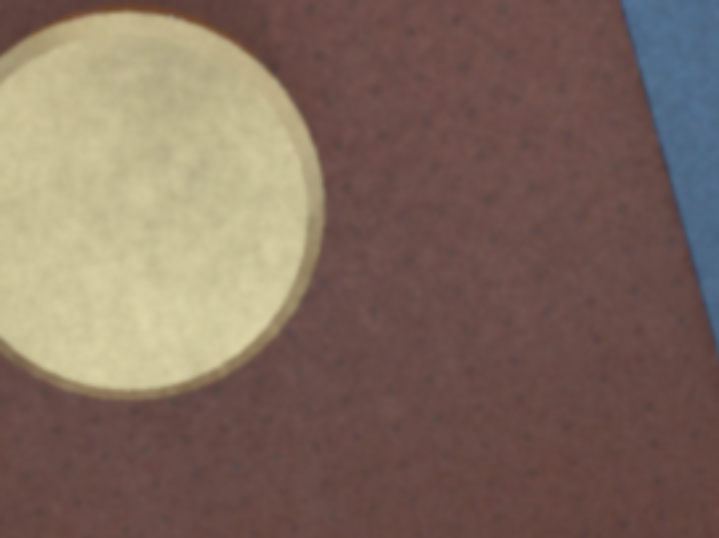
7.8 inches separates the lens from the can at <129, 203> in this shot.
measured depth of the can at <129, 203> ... 7.8 inches.
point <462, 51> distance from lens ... 8.9 inches.
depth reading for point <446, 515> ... 9.8 inches.
